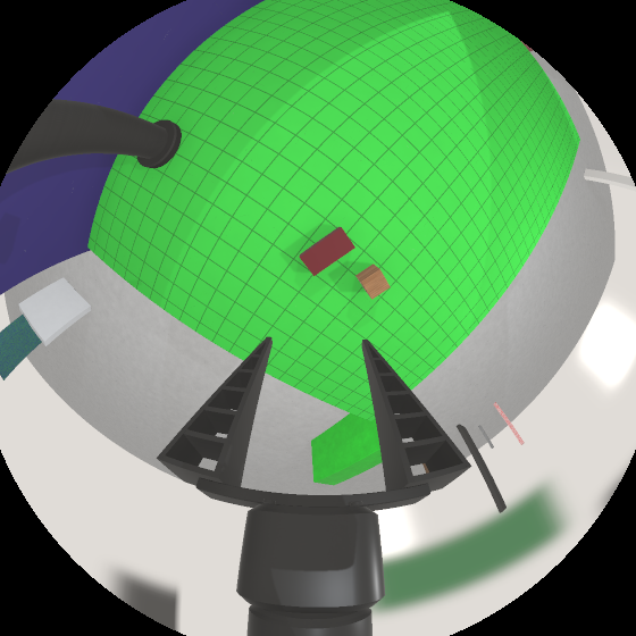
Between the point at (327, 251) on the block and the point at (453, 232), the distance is 24 centimetres.
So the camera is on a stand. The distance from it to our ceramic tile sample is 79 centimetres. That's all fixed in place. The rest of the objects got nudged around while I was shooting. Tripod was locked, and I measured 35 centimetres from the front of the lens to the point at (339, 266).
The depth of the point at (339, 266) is 35 centimetres.
